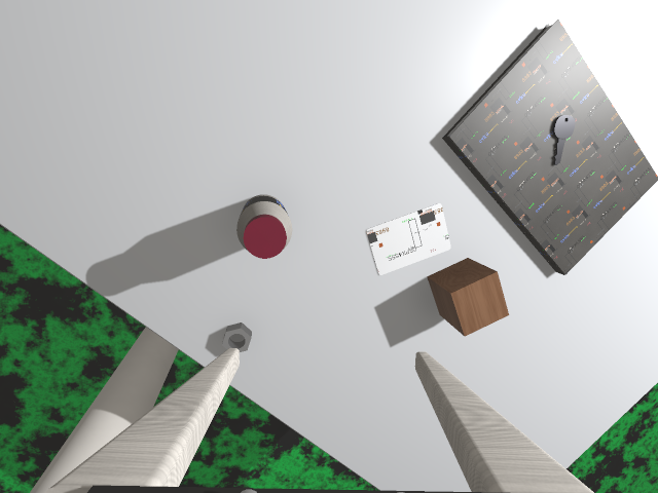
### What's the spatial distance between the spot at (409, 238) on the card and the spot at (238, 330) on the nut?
around 200 millimeters

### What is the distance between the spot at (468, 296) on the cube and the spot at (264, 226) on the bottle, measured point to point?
around 216 millimeters

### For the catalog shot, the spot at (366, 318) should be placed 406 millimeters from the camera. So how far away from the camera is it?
around 386 millimeters

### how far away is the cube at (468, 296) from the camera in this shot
around 343 millimeters

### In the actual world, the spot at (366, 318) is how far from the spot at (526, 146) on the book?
around 245 millimeters

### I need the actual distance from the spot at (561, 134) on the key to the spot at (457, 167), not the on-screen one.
around 111 millimeters

